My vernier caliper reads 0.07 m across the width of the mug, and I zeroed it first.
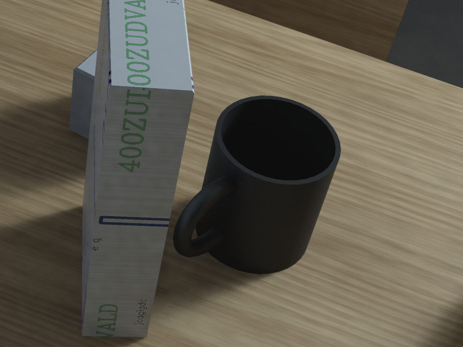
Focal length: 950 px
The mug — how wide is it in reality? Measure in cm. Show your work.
Physical size = 7.0 cm (as stated)
Answer: 7.0 cm
